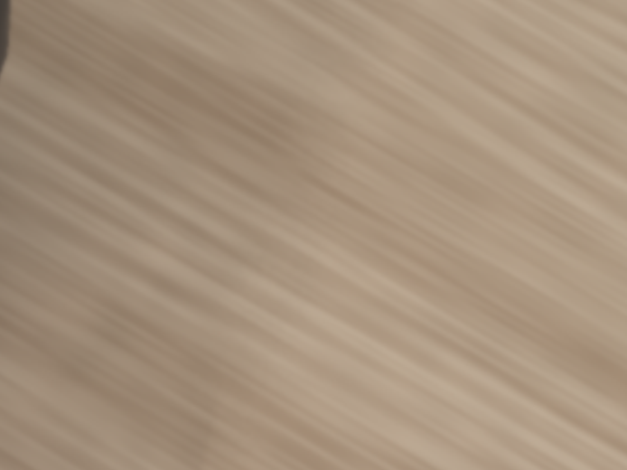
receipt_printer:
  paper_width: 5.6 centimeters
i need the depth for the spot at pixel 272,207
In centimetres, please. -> About 30.4 centimeters
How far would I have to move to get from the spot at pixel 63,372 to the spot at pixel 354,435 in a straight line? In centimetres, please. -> About 3.5 centimeters
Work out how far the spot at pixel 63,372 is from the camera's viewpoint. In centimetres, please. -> About 28 centimeters
